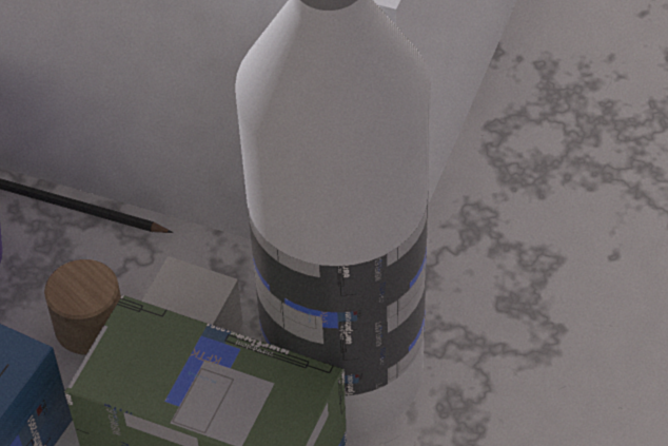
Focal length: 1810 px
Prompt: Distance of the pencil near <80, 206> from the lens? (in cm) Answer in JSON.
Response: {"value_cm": 107}

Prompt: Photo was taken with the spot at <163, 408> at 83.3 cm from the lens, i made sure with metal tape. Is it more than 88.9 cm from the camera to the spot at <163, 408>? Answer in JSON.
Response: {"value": false}

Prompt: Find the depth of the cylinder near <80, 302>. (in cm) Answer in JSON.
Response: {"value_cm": 91.1}

